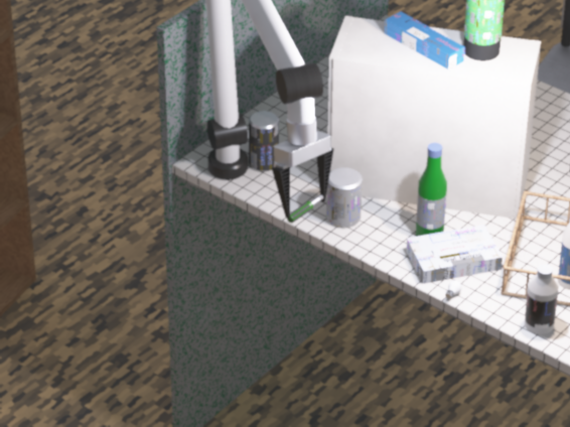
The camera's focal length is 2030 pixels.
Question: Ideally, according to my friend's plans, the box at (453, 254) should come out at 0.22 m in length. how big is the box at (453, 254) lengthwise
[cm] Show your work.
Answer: Depth ~ 419.2 cm
Edge pixels: (412, 261), (495, 246)
Size in pixels = sqrt((495 - 412)**2 + (261 - 246)**2) = 84 px
Real size = depth * size in pixels / focal length = 419.2 * 84 / 2030 = 17.3 cm
